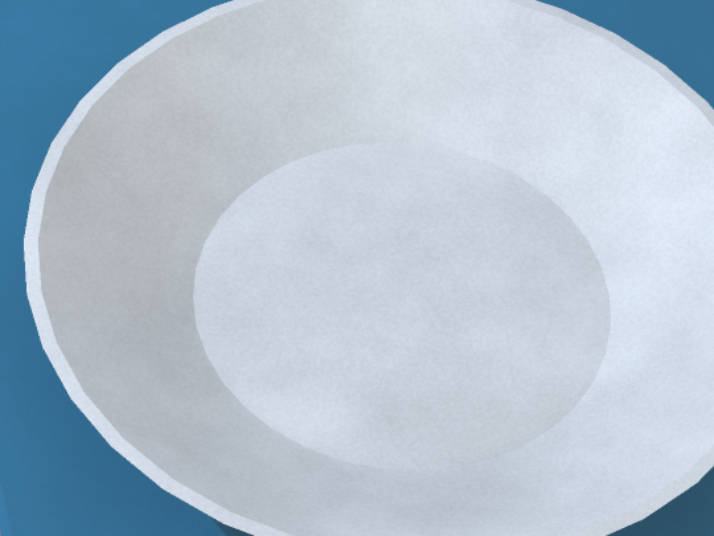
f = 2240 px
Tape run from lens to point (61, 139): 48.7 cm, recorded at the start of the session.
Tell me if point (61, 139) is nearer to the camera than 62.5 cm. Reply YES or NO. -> YES
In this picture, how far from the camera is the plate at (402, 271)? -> 49.4 cm
